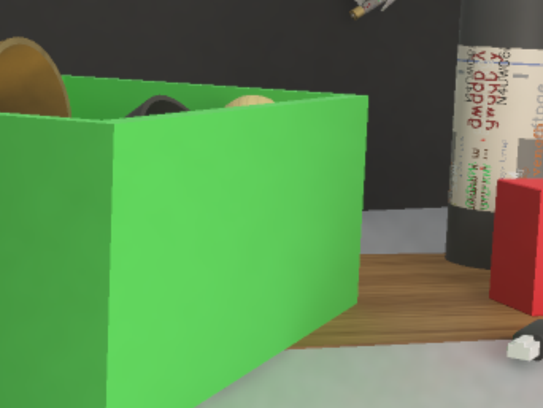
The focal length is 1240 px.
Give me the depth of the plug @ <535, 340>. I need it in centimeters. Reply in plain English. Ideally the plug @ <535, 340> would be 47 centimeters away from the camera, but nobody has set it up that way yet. In camera coordinates, the plug @ <535, 340> has a depth of 61 centimeters.
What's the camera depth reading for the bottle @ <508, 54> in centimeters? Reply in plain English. Along the camera's viewing axis, the bottle @ <508, 54> is 82 centimeters out.
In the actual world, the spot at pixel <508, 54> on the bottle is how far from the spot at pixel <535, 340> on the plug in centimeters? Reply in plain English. The 3D distance between the spot at pixel <508, 54> on the bottle and the spot at pixel <535, 340> on the plug comes to 27 centimeters.
